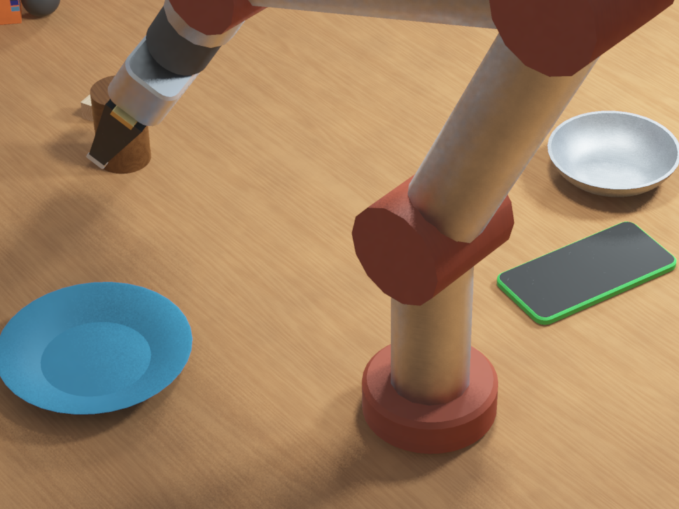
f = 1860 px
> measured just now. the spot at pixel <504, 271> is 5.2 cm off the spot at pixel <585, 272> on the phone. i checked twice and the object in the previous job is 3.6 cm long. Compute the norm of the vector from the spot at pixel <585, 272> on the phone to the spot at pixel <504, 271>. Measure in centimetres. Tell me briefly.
Straight line: 5.2 cm.
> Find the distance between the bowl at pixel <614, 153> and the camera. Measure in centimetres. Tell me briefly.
130.9 cm from the camera.
